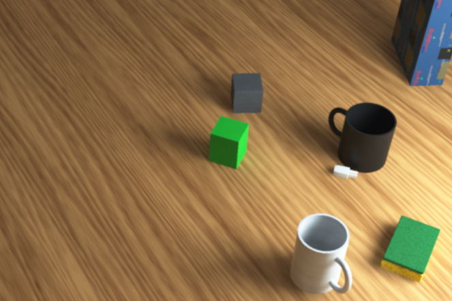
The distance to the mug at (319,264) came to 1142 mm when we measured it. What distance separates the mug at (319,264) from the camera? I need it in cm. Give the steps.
Depth ≈ 114.2 cm (as stated)
There's nothing to calculate: the depth is 114.2 cm.
